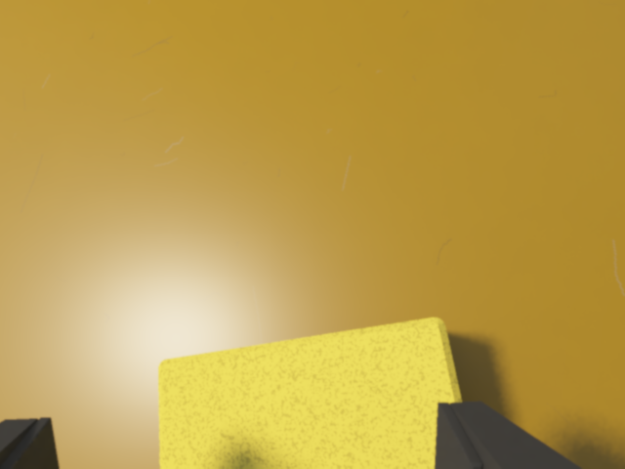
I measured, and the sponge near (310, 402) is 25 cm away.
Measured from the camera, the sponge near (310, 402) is 25 cm away.
